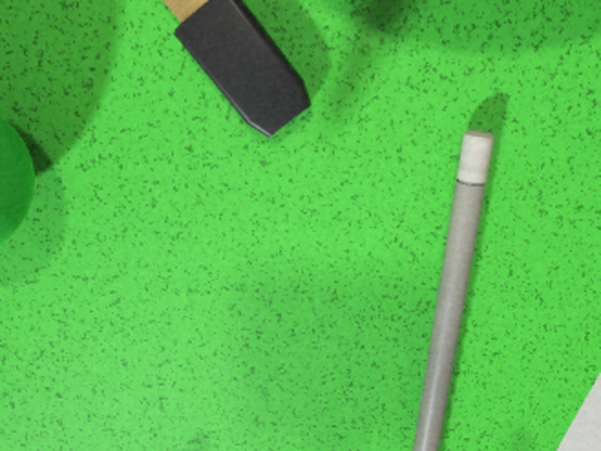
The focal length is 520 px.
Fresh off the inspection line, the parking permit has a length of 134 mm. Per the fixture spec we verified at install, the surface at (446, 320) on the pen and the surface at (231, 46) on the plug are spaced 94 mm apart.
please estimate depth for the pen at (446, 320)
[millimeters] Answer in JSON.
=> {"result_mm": 147}
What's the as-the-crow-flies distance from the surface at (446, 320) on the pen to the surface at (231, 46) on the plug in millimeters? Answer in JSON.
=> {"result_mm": 94}
